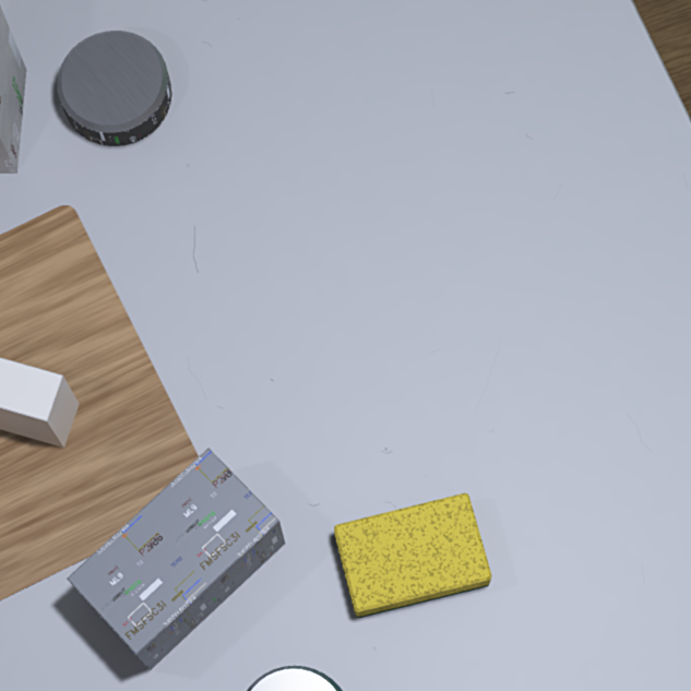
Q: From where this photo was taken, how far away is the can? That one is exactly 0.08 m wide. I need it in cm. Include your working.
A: True span ≈ 8.0 cm (your figure)
Endpoints: (60, 102), (167, 75)
Span in pixels = √((167 - 60)² + (102 - 75)²) = 110 px
Focal length ≈ 1850 px
Distance from the camera = focal length × true span / span in pixels = 1850 × 8.0 / 110 = 134.5 cm
